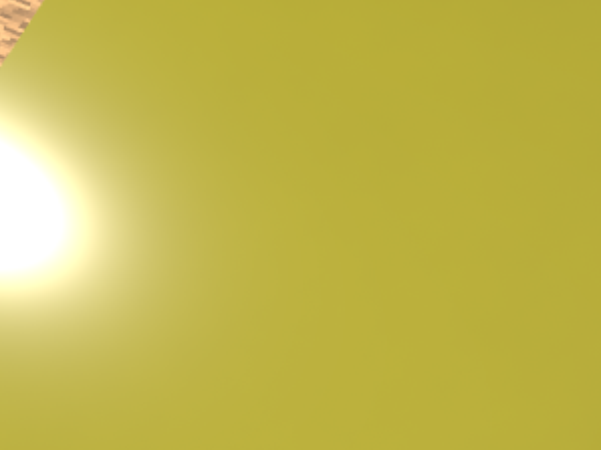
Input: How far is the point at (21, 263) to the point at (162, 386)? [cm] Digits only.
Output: 9.2
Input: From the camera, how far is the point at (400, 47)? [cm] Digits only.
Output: 30.6
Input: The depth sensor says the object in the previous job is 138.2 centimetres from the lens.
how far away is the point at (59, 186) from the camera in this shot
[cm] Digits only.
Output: 32.2
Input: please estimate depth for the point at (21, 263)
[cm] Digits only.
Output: 31.1
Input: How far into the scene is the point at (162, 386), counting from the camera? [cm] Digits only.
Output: 27.3
